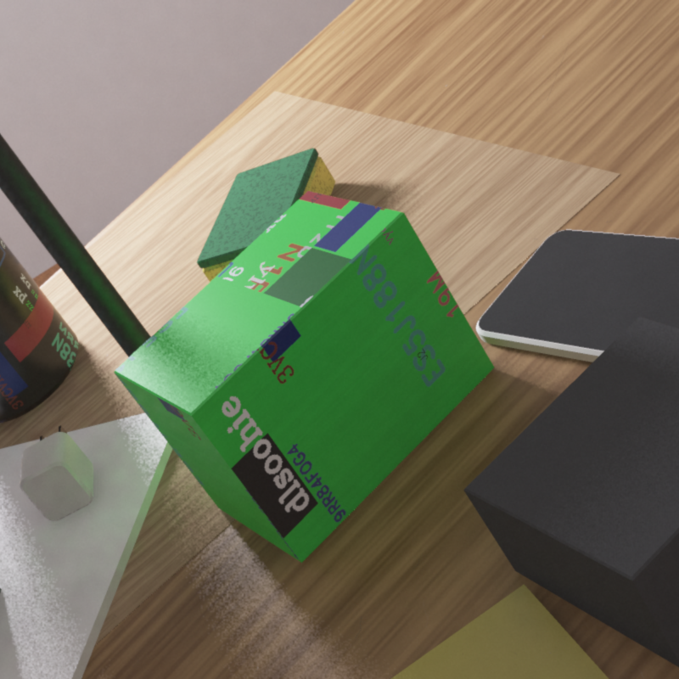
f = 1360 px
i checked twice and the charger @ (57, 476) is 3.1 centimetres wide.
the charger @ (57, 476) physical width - 3.1 centimetres
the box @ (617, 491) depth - 38.1 centimetres
